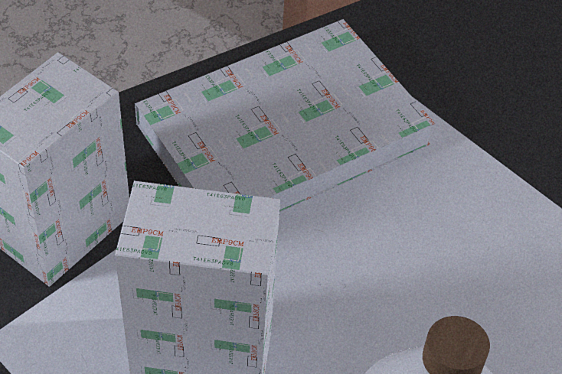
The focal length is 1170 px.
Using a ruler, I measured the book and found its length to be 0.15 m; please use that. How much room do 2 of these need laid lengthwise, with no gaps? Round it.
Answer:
0.3 m.
